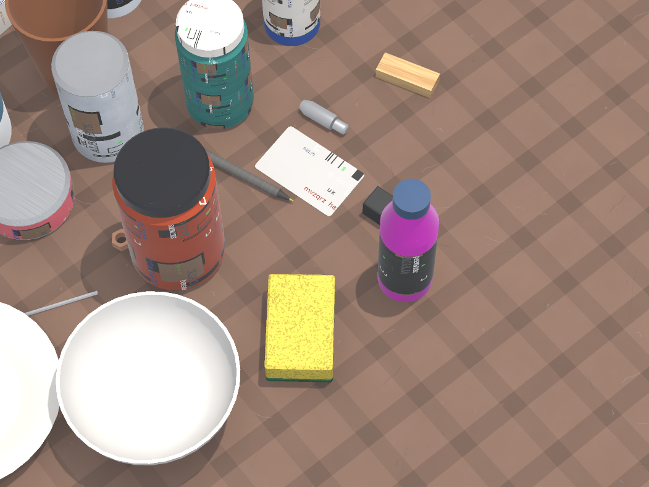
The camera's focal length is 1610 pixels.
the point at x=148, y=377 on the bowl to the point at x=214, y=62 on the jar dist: 0.9 feet
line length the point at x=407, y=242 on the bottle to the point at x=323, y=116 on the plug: 0.7 feet
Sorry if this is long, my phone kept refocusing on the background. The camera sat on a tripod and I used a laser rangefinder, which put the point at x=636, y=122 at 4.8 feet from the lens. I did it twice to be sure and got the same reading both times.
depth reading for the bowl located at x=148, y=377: 4.4 feet
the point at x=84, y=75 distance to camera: 4.4 feet
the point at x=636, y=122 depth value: 4.8 feet
